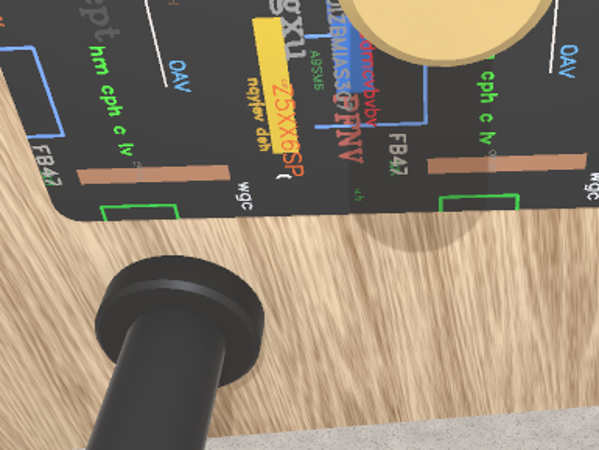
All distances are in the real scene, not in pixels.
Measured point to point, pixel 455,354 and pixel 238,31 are 9 inches apart.
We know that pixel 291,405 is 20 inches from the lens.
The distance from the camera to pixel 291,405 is 20 inches.
